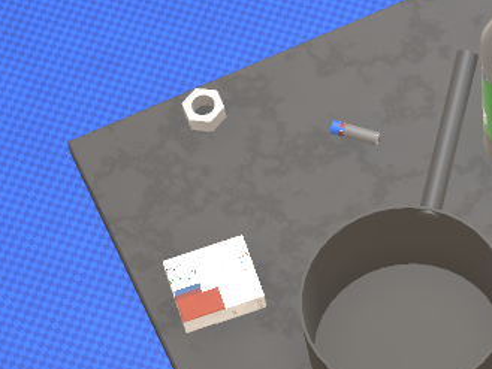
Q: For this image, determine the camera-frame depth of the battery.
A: 2.58 m
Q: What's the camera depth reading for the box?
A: 2.47 m
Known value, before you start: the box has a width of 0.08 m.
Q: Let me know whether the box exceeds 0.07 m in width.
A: yes
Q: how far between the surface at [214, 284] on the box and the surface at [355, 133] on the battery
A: 0.22 m
